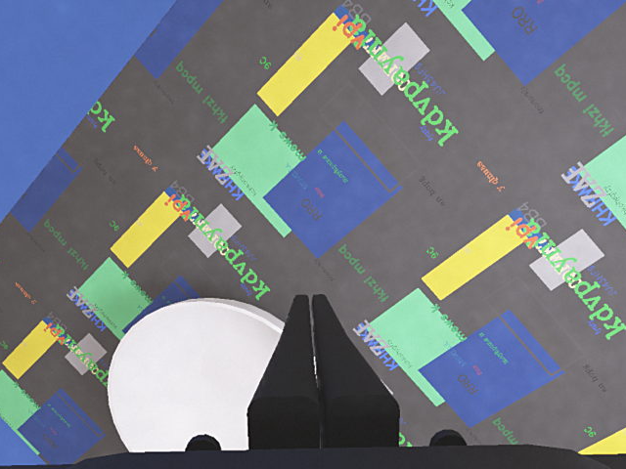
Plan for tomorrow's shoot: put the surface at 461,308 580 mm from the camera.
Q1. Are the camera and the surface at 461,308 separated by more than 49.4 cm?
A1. Nope.

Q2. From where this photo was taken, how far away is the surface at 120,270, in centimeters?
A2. 37 cm.

